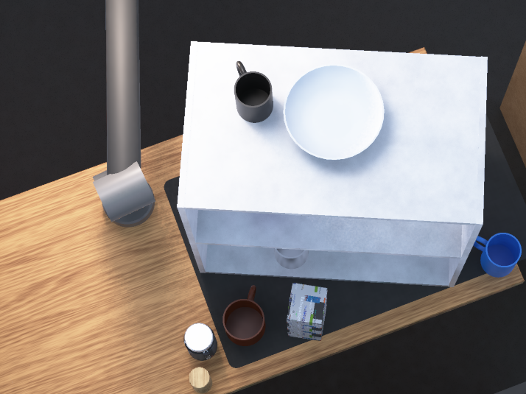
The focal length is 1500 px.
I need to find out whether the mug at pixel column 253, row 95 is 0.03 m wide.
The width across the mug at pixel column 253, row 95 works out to 0.07 m.
